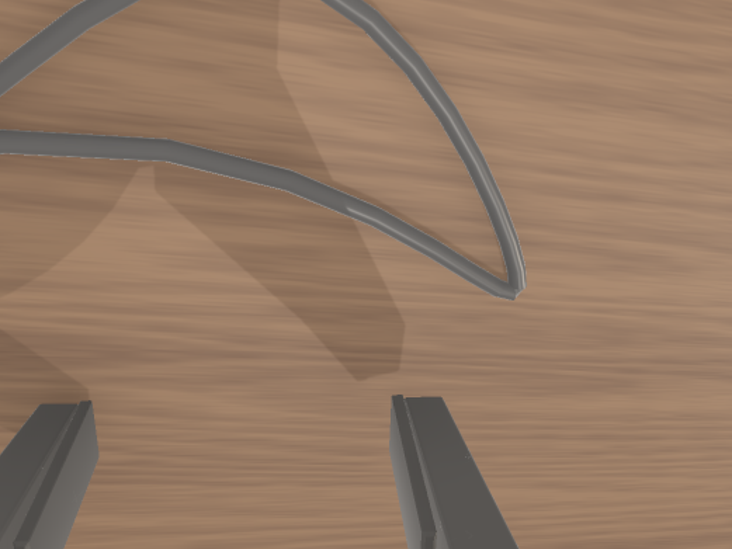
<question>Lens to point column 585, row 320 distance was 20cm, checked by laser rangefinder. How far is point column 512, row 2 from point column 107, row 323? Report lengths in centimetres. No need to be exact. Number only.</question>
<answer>11</answer>
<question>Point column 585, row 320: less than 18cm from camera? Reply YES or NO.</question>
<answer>NO</answer>
